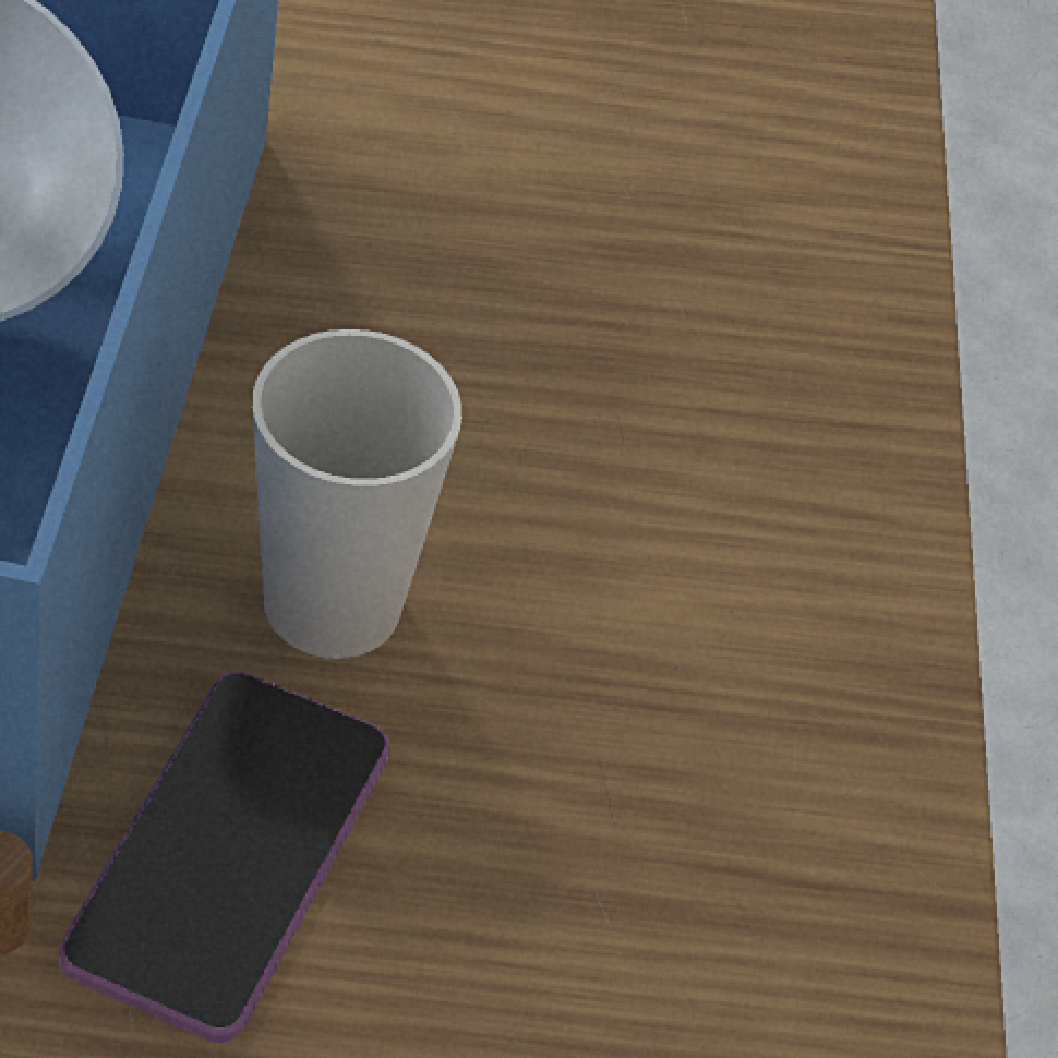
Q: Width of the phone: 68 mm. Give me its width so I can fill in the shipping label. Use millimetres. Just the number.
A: 68
